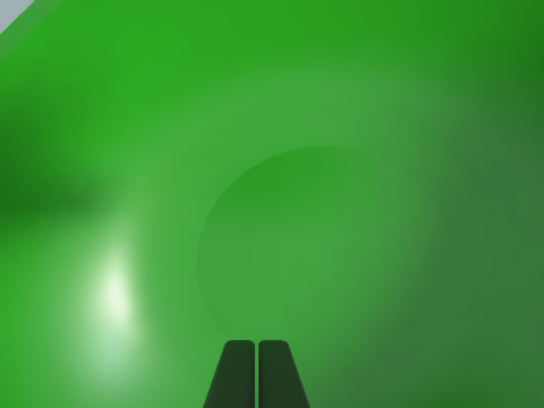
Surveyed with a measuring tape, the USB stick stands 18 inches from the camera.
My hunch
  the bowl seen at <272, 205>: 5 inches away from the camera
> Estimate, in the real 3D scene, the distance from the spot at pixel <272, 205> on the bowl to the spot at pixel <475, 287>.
~2.6 inches
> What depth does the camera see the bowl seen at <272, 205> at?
~6.2 inches
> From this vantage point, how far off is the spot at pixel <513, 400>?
~6.4 inches
